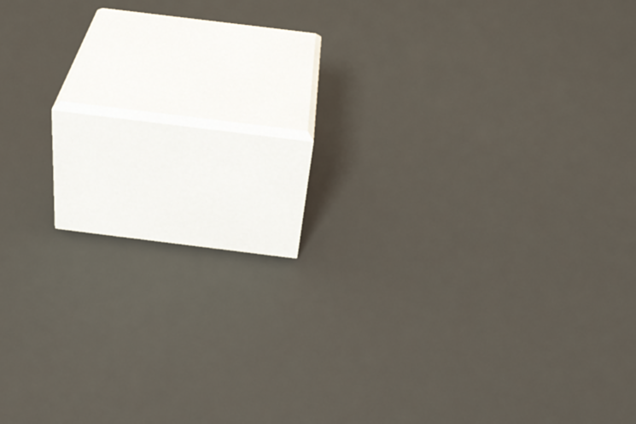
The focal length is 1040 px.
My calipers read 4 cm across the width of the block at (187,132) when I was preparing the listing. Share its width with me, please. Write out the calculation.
Actual size ≈ 4.0 cm (as stated)
No estimate is needed, so the answer is 4.0 cm.
